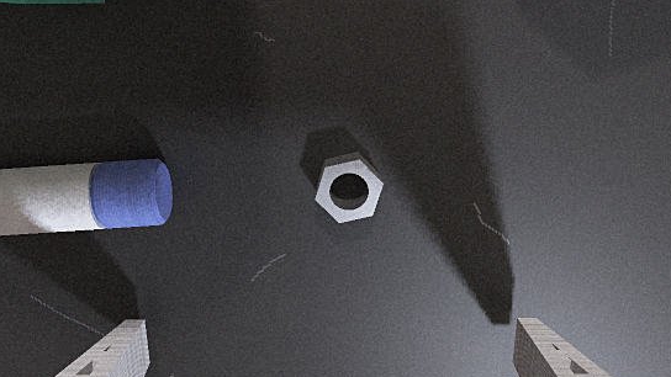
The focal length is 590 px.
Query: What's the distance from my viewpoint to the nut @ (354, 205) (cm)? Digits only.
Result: 12.8
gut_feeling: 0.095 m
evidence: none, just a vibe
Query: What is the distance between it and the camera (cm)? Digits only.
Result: 12.8
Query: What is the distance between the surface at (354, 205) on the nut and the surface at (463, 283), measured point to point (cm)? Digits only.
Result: 3.4
